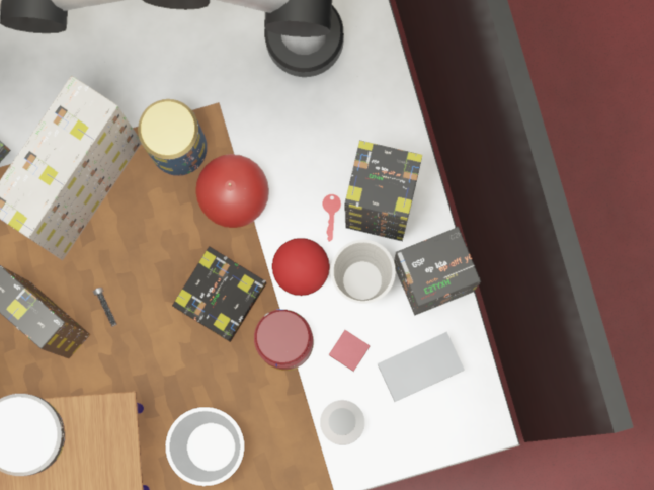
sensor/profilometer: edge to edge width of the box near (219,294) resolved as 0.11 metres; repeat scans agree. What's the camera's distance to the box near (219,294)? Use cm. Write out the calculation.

Real span = 11.0 cm (your figure)
Opposite edges: (190, 275), (248, 312)
Apparent span = √((248 - 190)² + (312 - 275)²) = 69 px
Focal length ≈ 1780 px
Depth = focal length · real span / apparent span = 1780 · 11.0 / 69 = 283.8 cm
